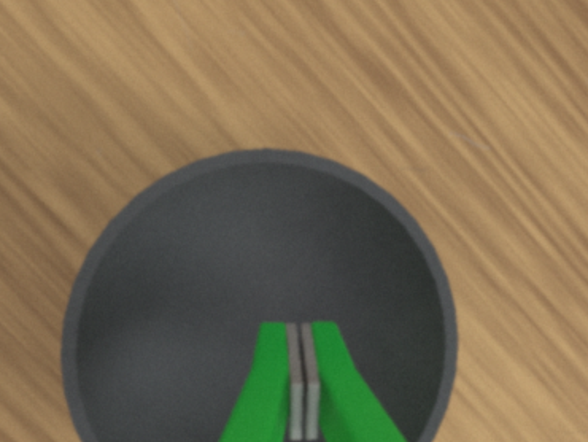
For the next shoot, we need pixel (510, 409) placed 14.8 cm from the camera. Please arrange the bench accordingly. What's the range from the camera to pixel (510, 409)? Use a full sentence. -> Measured from the camera, pixel (510, 409) is 17.8 cm away.
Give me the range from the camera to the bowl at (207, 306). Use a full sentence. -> Seen from the camera, the bowl at (207, 306) lies at a depth of 15.9 cm.
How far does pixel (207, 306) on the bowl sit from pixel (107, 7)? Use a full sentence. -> Measured point to point, pixel (207, 306) on the bowl and pixel (107, 7) are 7.6 cm apart.
